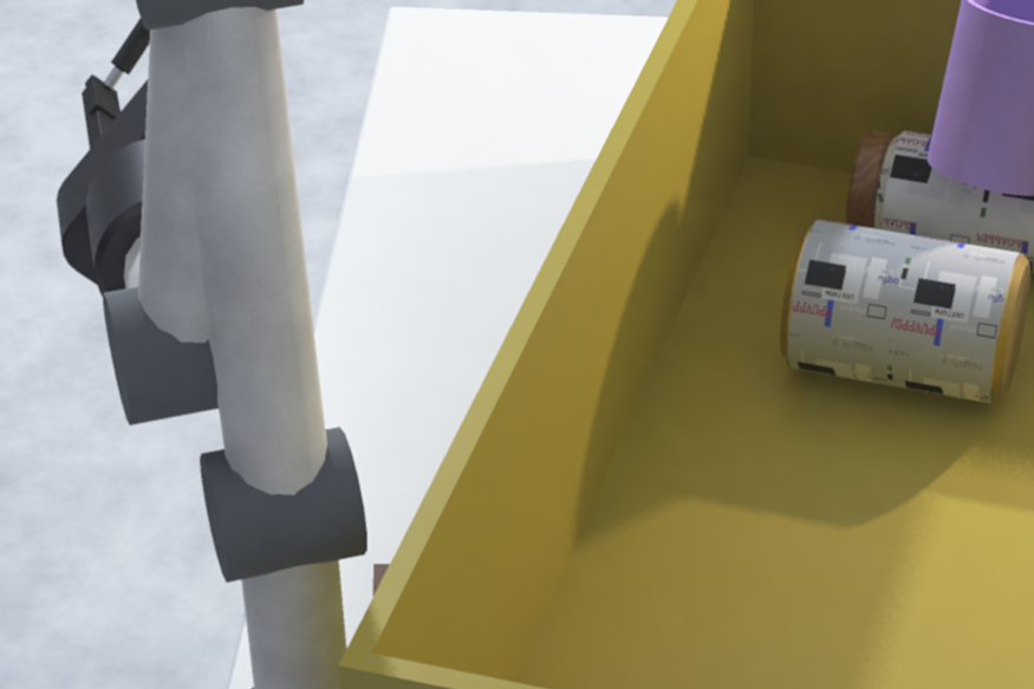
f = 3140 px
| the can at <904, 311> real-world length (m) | 0.12 |
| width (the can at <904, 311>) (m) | 0.07 |
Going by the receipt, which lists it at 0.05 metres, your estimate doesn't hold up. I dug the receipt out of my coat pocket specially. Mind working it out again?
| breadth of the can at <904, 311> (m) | 0.05 |
